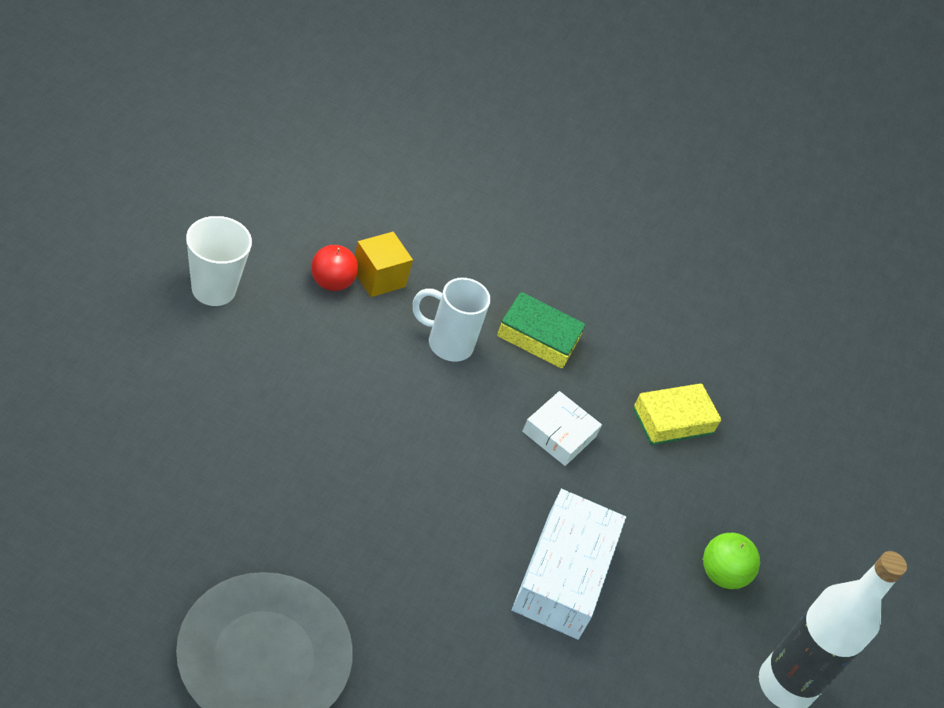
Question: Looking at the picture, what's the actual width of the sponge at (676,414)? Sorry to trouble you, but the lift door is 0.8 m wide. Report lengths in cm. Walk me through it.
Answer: Distance from the camera: about 192.2 cm
Endpoints: (672, 388), (681, 439)
Size in the image = sqrt((681 - 672)^2 + (439 - 388)^2) = 52 px
Focal length: about 1350 px
Actual size = distance from the camera * size in the image / focal length = 192.2 * 52 / 1350 = 7.4 cm
